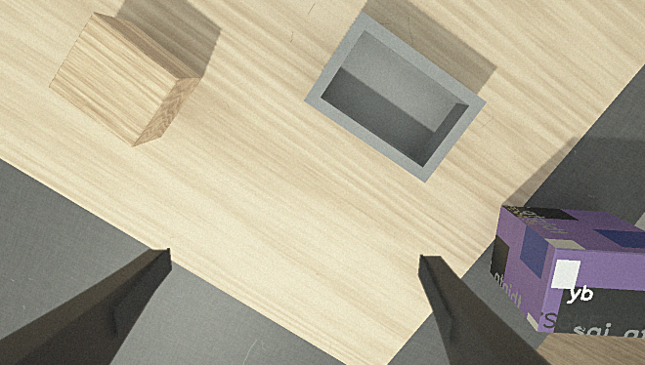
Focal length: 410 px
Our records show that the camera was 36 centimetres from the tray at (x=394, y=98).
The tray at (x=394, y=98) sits 36 centimetres from the camera.
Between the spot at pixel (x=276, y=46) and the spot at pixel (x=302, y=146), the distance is 9 centimetres.
